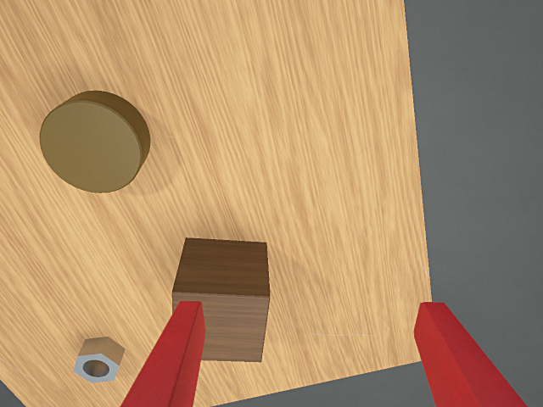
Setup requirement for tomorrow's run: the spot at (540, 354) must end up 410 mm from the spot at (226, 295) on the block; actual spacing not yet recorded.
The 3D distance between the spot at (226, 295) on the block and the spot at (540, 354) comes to 306 mm.
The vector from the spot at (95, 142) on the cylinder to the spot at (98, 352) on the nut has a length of 177 mm.
